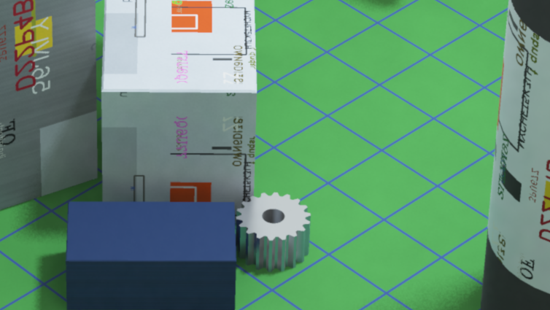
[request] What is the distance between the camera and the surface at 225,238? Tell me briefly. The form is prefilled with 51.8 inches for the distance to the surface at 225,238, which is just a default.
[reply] About 45 inches.
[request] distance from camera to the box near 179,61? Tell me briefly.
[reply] It's about 45.7 inches away.
